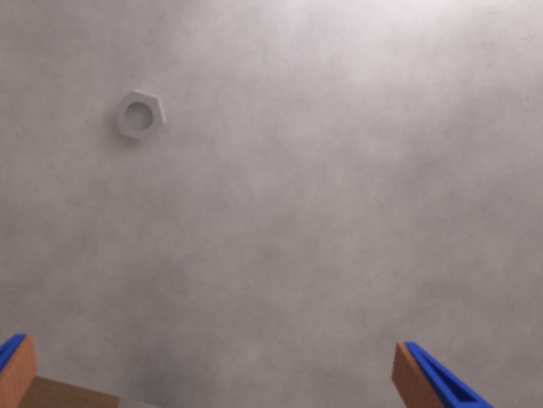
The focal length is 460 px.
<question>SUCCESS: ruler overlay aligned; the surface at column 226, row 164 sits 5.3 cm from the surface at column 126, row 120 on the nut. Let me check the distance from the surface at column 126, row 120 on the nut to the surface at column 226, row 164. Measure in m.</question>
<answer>0.053m</answer>
